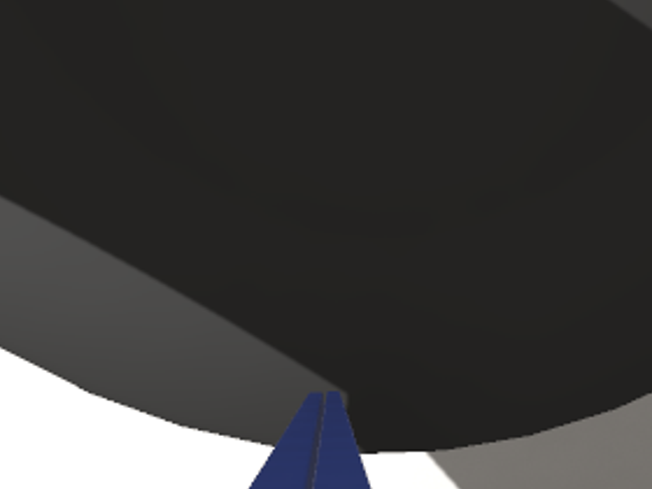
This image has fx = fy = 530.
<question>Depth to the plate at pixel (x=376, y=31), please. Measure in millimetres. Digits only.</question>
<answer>88</answer>
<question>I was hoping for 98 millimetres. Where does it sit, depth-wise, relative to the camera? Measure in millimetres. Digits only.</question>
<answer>88</answer>
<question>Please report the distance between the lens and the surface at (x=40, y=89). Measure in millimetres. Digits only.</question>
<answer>96</answer>
